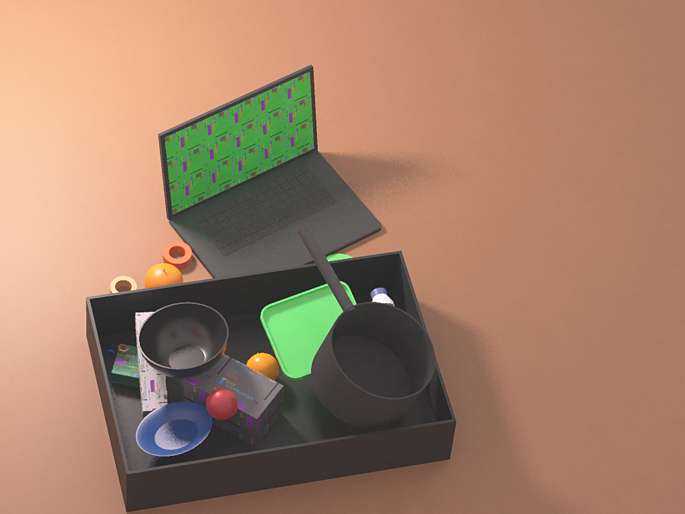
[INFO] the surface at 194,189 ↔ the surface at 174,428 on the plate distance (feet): 1.9
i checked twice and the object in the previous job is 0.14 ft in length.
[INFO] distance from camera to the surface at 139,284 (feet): 17
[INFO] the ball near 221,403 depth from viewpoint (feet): 16
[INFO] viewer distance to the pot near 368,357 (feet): 16.3
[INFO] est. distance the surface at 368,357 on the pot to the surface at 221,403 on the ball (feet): 1
